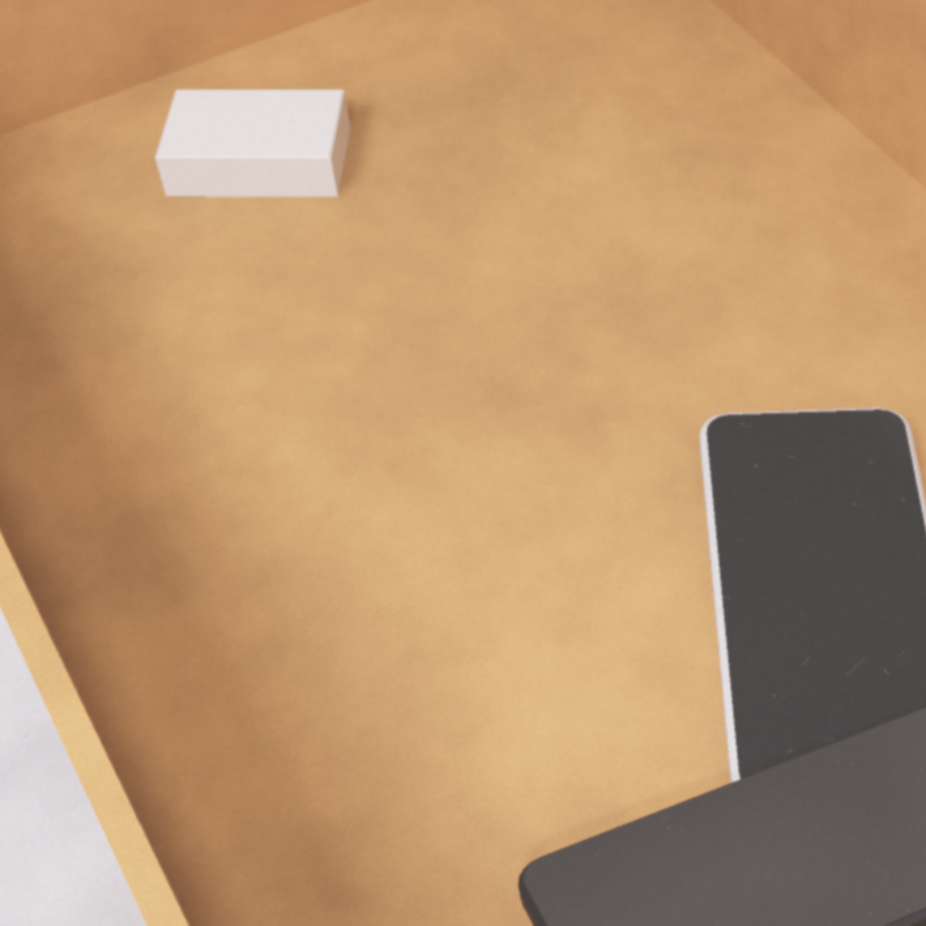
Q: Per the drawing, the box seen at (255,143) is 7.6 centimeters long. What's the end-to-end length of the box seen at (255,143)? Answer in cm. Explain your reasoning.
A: Physical span = 7.6 cm (from the question)
There's nothing to calculate: the length is 7.6 cm.
